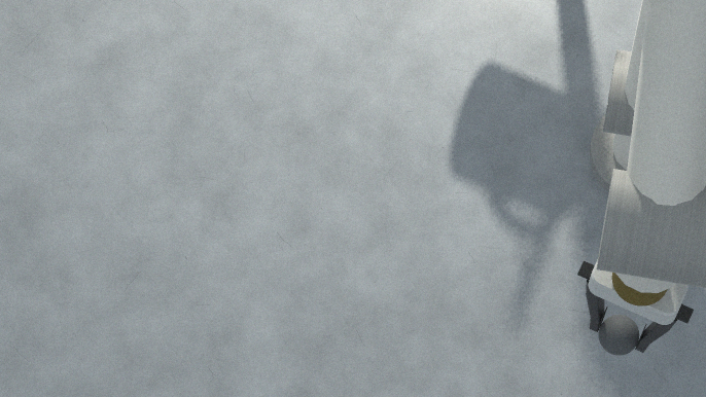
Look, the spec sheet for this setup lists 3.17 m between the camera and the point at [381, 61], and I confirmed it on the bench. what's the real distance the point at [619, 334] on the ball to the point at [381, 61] Around 0.71 m.
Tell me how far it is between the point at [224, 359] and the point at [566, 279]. Around 0.5 m.
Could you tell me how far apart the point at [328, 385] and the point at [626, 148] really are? Around 0.53 m.
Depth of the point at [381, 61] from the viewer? 3.17 m.
